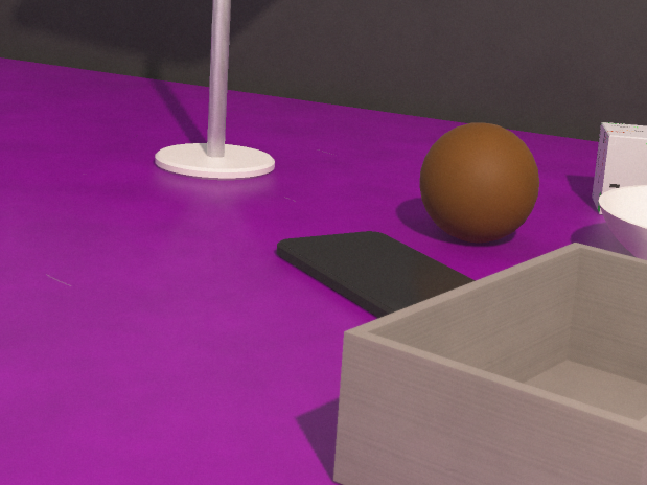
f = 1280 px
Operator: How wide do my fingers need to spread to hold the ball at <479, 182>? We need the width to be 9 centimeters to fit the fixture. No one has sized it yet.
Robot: 7.1 centimeters
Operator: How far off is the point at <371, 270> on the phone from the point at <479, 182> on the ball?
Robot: 9.7 centimeters
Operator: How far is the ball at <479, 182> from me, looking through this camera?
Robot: 73.9 centimeters
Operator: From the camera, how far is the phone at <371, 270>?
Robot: 68.2 centimeters
